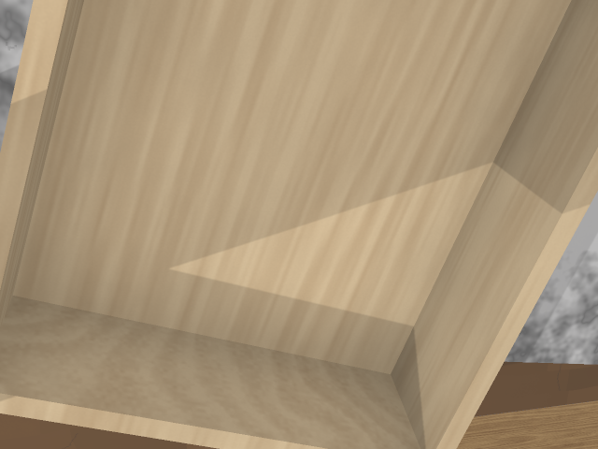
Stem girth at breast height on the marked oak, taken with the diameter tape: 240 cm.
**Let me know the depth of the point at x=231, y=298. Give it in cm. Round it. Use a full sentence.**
The range from the camera to the point at x=231, y=298 is 30 cm.

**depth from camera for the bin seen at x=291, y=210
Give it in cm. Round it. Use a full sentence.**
Along the camera's viewing axis, the bin seen at x=291, y=210 is 29 cm out.

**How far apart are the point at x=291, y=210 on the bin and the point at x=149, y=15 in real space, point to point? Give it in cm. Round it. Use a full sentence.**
The direct distance between the point at x=291, y=210 on the bin and the point at x=149, y=15 works out to 9 cm.

